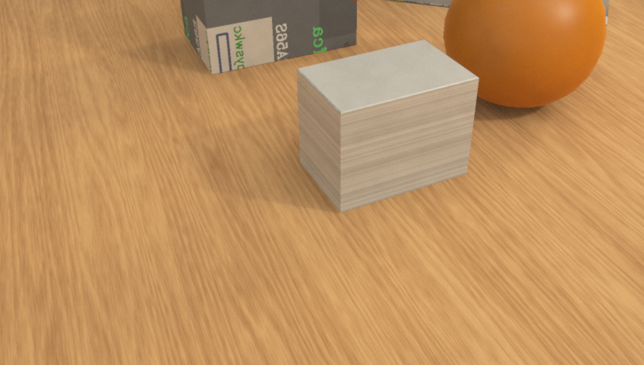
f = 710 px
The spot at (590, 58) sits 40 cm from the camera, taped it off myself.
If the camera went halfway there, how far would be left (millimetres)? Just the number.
200

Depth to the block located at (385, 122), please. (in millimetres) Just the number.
339

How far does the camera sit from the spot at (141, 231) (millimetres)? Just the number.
349

